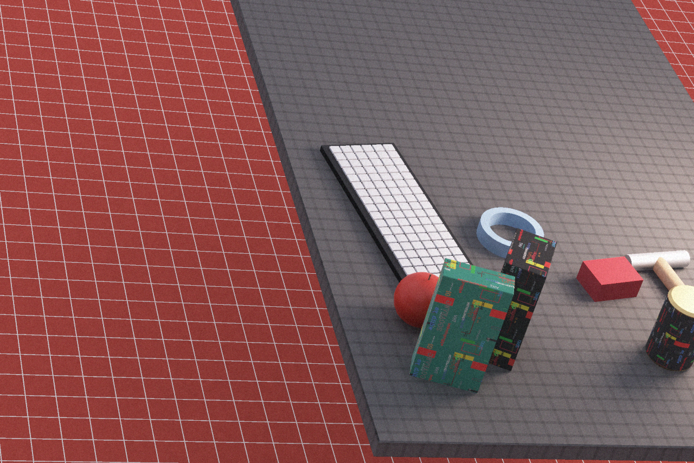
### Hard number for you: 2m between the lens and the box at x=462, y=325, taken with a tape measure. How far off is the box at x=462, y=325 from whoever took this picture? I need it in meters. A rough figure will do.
2m.

